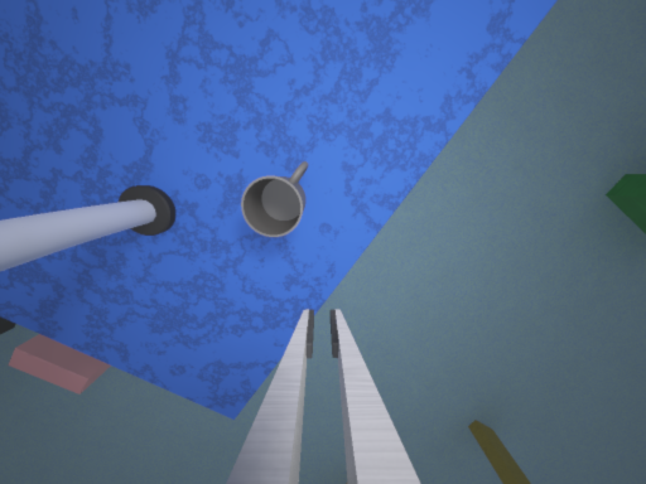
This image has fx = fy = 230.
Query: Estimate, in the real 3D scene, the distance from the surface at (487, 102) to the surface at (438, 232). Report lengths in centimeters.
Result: About 61.6 cm apart.
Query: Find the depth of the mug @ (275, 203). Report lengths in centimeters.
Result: Around 41.8 cm.
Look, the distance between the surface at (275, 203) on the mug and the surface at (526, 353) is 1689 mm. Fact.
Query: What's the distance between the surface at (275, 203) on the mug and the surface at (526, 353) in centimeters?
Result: According to the information above, 168.9 cm.
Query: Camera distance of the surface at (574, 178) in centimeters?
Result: That's 102.1 cm.
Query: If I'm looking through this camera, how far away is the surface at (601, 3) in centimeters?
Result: That's 84.4 cm.
